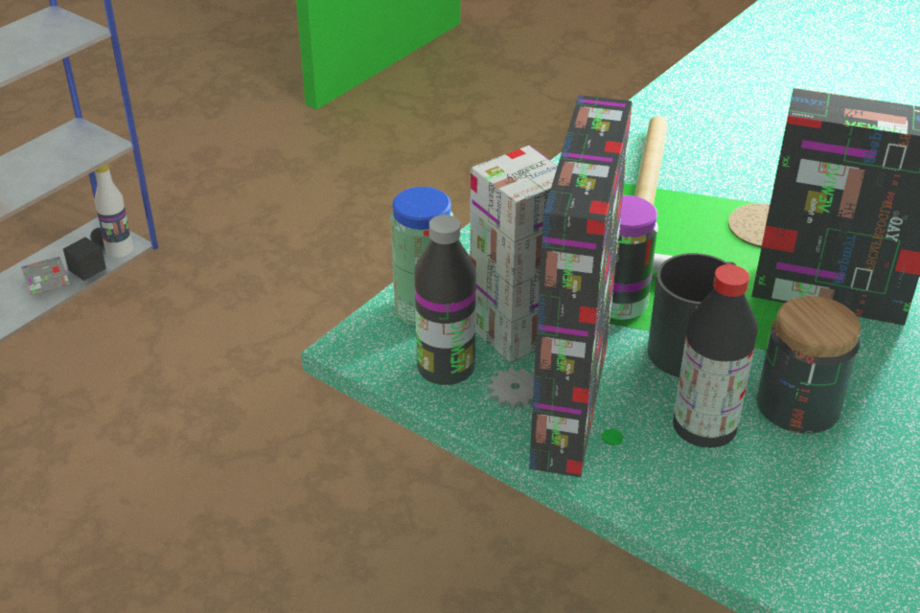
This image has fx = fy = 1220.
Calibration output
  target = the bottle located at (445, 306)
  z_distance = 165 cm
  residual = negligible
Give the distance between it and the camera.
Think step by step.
Depth = 165.0 cm (given)
Answer: 165.0 cm
